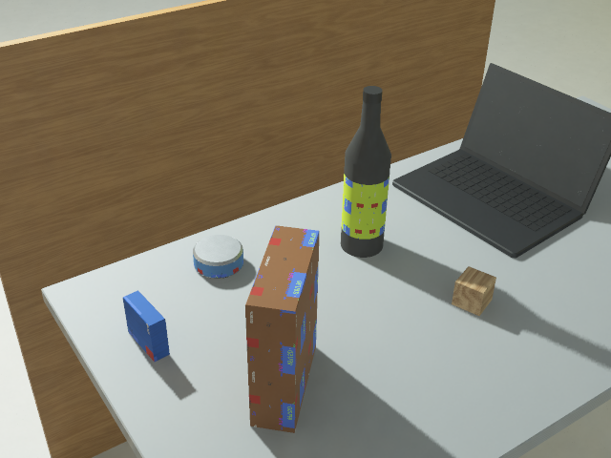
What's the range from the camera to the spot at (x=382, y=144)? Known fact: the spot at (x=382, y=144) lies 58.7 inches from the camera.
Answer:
58.7 inches
